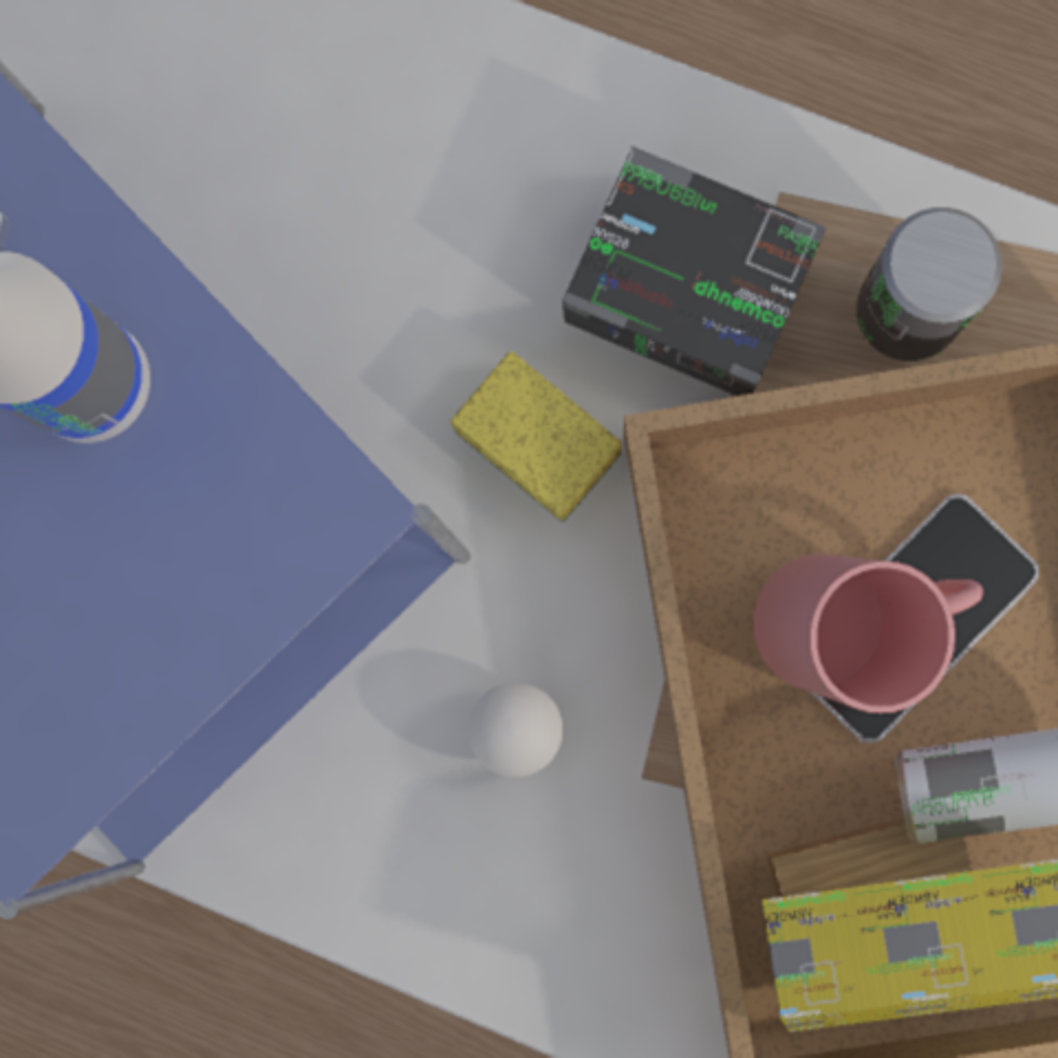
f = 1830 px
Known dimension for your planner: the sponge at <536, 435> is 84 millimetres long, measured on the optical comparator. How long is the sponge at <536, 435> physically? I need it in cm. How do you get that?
Actual span ~ 8.4 cm (your figure)
So the length is 8.4 cm.
